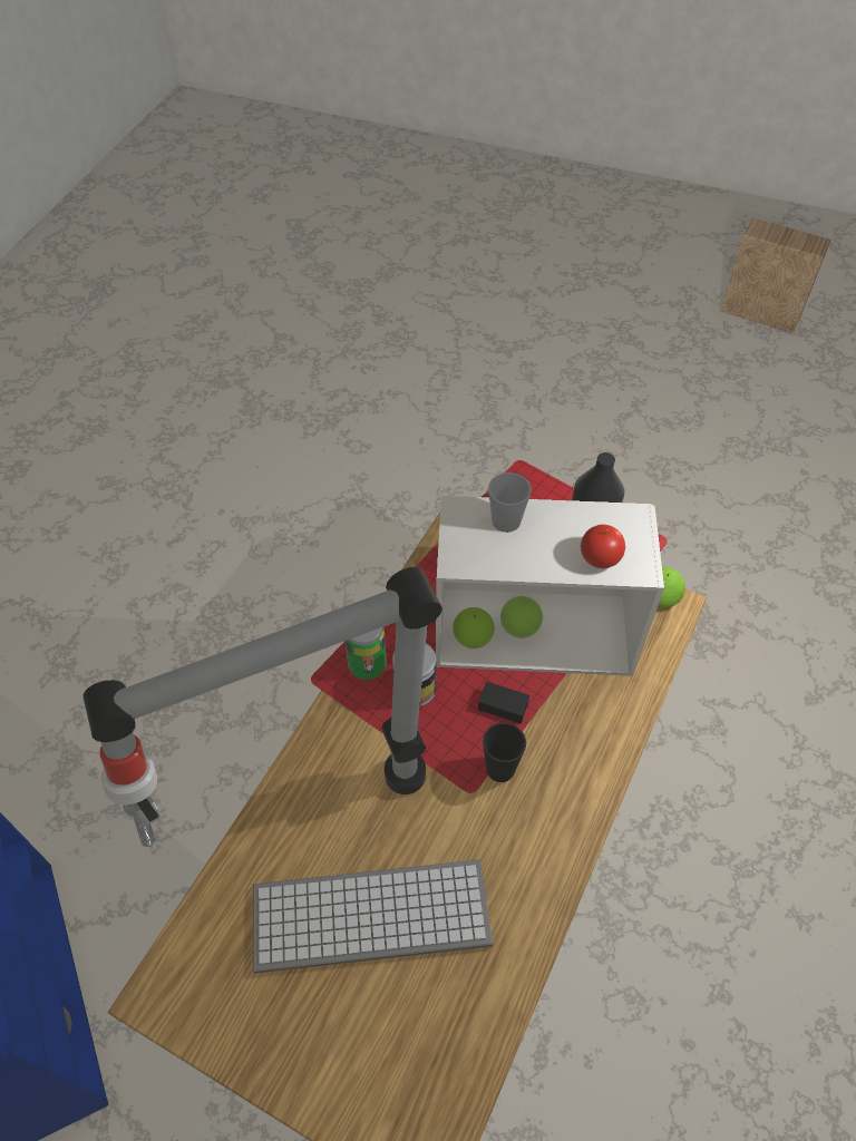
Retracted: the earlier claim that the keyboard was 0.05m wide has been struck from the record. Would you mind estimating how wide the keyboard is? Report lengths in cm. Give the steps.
Depth ≈ 143.7 cm
Edge pixels: (363, 872), (373, 960)
Size in the image = √((373 − 363)² + (960 − 872)²) = 89 px
Focal length ≈ 940 px
Real size = depth × size in the image ÷ focal length = 143.7 × 89 ÷ 940 = 13.6 cm
